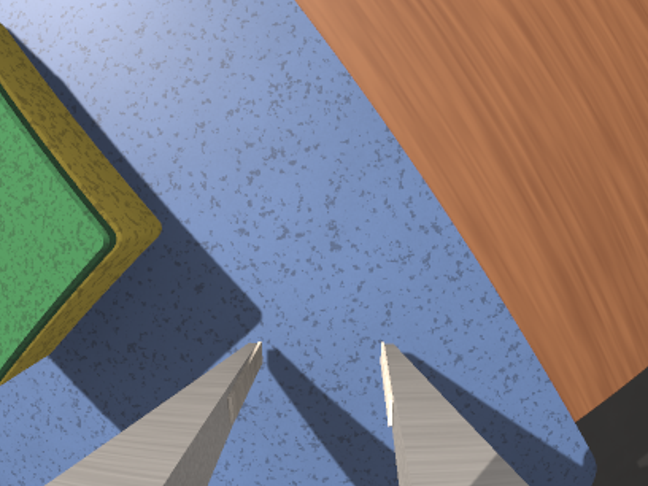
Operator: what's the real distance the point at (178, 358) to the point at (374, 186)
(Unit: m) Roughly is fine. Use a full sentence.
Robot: Measured point to point, the point at (178, 358) and the point at (374, 186) are 0.08 m apart.
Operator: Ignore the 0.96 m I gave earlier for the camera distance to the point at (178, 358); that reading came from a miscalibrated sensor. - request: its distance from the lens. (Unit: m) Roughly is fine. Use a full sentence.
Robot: The range from the camera to the point at (178, 358) is 0.15 m.
